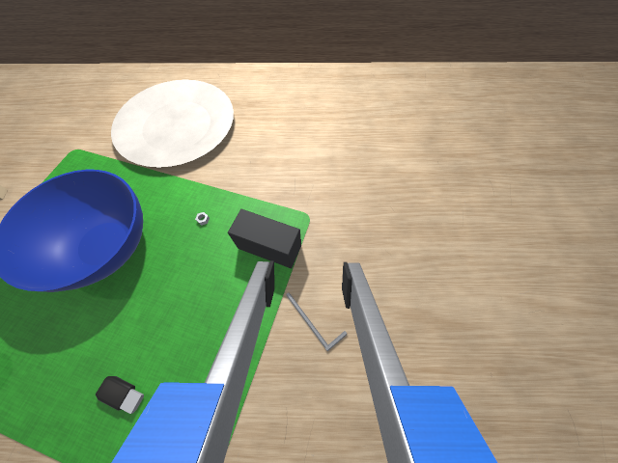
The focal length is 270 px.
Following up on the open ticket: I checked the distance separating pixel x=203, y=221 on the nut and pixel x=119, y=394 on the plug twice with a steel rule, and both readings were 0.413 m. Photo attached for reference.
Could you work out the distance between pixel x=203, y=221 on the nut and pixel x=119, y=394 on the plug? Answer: 0.413 m.
